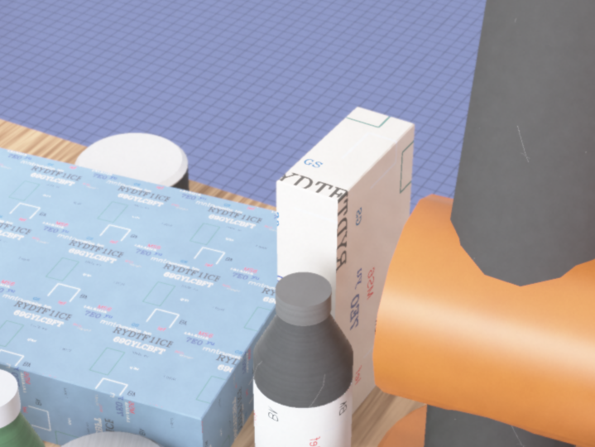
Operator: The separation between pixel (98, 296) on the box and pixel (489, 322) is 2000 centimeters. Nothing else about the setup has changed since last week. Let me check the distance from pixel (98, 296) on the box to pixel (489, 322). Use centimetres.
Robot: I think there's been a mix-up: it looks like 30.3 centimeters, not 2000 centimeters.
